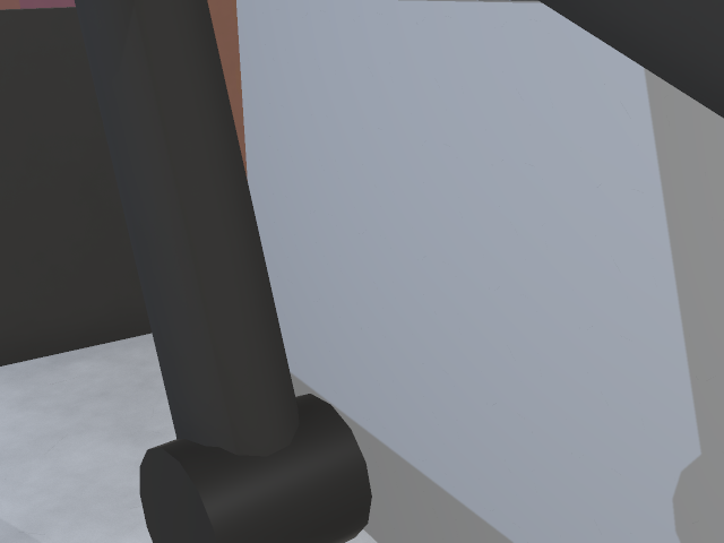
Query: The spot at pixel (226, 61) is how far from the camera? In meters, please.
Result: 2.934 meters
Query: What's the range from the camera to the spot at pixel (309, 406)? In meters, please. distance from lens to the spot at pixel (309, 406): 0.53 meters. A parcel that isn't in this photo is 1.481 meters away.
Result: 0.53 meters
